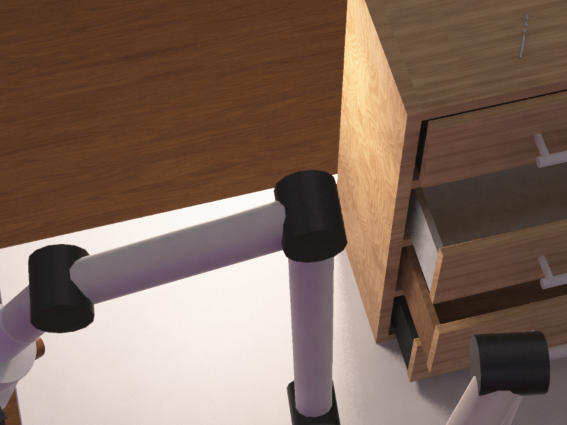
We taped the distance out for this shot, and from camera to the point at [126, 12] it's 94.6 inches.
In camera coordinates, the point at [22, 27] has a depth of 93.9 inches.
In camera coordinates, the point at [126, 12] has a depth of 94.6 inches.
